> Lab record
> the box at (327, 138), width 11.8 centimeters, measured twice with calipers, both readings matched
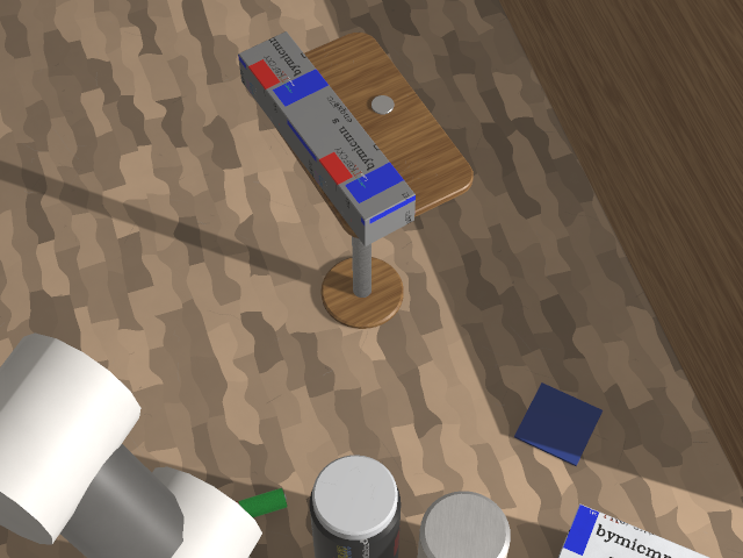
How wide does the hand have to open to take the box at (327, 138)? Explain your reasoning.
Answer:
Physical span = 11.8 cm (from the question)
So the width is 11.8 cm.
